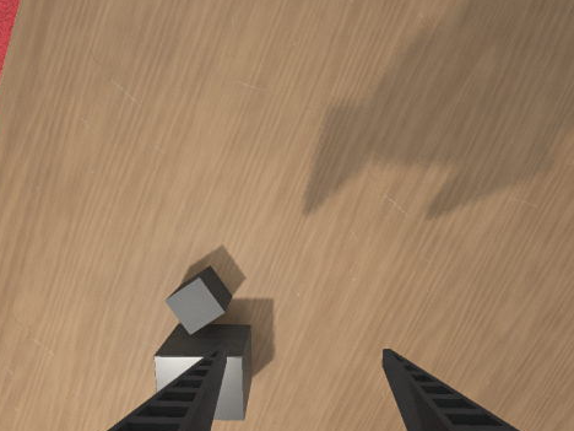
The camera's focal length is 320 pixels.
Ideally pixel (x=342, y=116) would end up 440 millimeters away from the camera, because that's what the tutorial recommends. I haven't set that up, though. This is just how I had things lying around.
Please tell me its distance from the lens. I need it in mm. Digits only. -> 204
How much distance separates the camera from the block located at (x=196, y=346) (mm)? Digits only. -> 192
